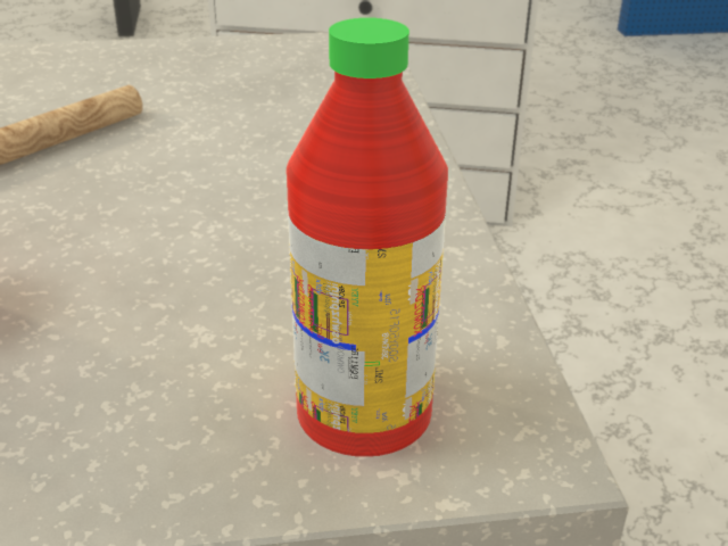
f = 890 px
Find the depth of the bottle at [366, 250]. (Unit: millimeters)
About 343 mm
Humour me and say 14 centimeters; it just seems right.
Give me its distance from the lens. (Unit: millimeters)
About 343 mm
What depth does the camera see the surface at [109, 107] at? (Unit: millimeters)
About 689 mm
